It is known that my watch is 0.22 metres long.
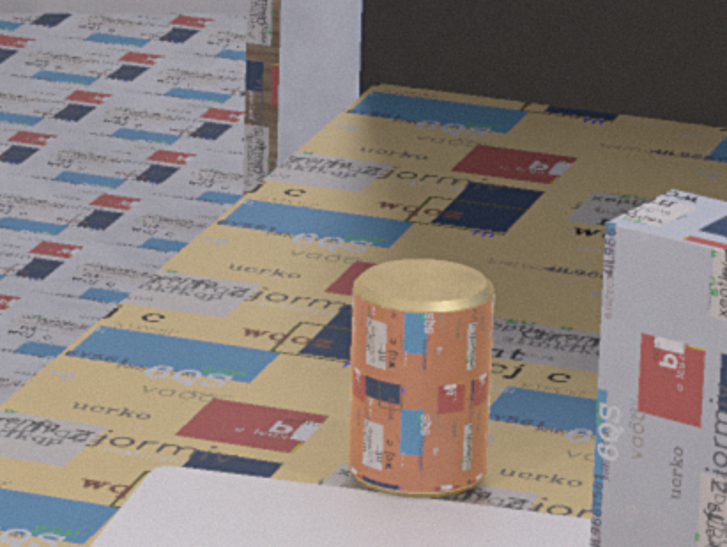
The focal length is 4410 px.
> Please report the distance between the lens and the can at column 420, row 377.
2.3 metres.
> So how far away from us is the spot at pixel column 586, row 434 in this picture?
2.42 metres.
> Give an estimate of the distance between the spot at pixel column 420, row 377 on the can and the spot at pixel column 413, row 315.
0.03 metres.
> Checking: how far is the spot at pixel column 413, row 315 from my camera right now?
2.28 metres.
